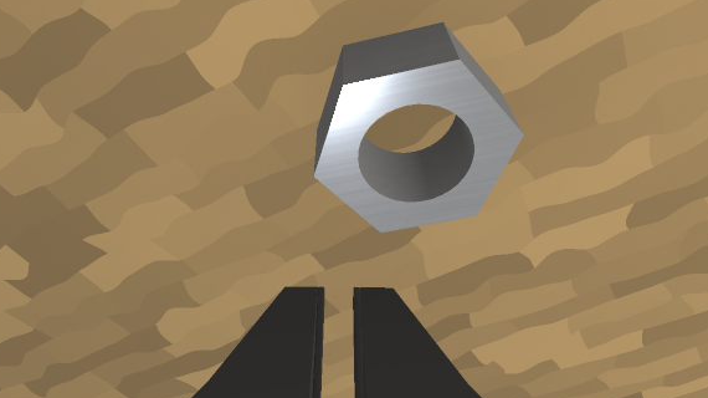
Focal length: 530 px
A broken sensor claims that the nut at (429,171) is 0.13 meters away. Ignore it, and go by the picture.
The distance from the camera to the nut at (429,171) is 0.126 meters.
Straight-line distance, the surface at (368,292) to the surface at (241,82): 0.058 meters.
